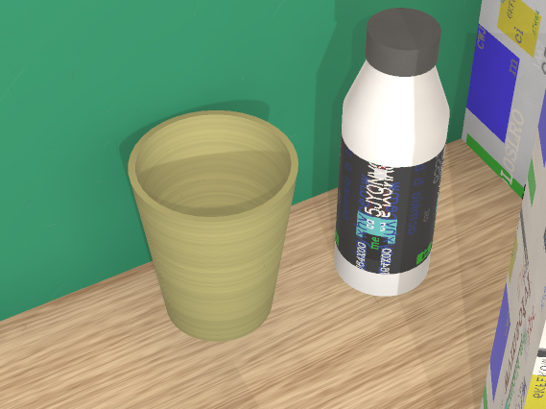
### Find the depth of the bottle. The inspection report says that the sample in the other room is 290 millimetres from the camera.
473 millimetres.

